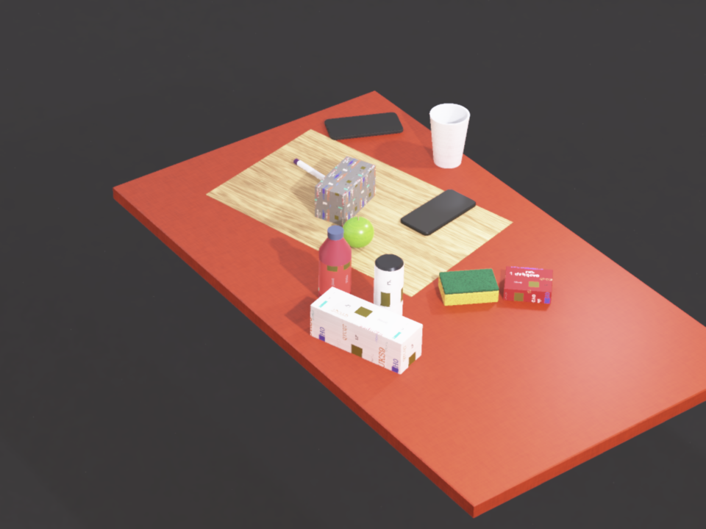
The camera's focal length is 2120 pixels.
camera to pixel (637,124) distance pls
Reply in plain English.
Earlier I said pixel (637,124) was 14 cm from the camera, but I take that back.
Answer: Its depth is about 620 cm.
